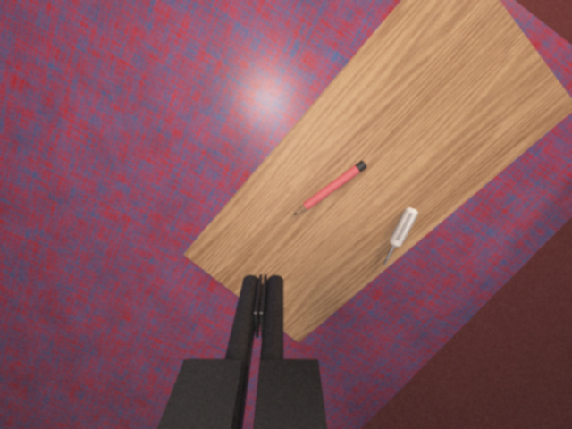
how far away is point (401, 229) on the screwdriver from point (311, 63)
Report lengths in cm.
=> 24
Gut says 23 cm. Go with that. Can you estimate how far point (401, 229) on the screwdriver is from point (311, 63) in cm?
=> 24
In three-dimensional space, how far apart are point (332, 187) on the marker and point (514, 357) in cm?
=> 184
